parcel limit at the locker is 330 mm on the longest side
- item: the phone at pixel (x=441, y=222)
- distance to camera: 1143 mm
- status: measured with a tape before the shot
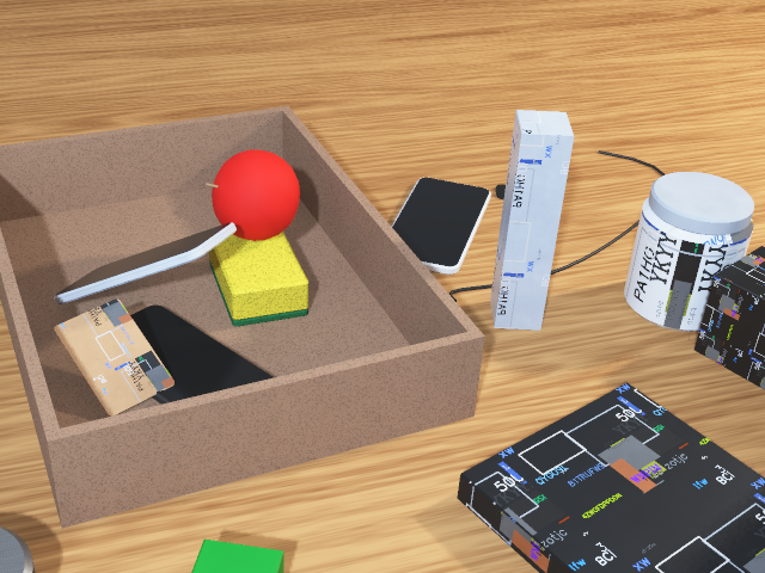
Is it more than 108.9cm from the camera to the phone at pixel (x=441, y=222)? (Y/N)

Y

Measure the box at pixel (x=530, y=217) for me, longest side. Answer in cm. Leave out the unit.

20.9

